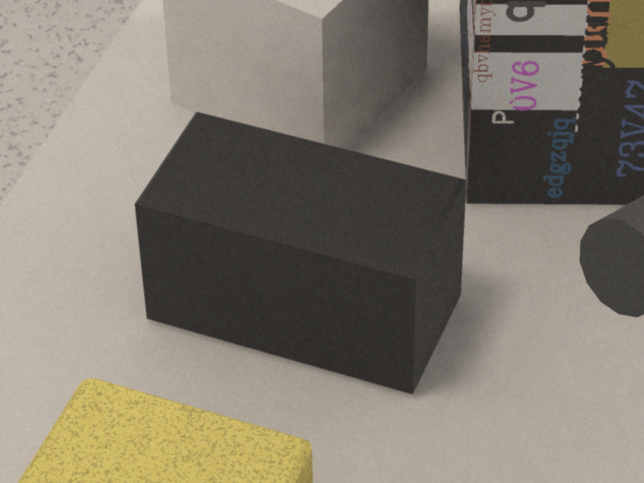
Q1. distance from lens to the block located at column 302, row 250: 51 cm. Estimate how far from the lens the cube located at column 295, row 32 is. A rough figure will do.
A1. Around 57 cm

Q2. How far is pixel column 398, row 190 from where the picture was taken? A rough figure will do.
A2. Around 52 cm

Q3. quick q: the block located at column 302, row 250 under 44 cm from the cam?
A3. No

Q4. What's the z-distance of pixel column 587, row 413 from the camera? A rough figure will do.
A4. Around 53 cm

